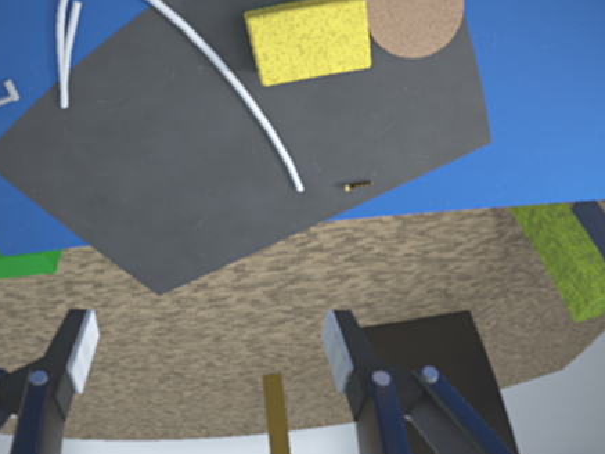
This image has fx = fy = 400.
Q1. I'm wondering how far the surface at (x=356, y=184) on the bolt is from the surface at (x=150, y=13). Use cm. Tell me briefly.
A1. They're about 28.5 cm apart.

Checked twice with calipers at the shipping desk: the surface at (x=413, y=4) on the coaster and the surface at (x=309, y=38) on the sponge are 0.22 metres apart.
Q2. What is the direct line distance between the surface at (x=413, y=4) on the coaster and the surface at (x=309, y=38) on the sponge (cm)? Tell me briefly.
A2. 22 cm, going by the figure you gave.

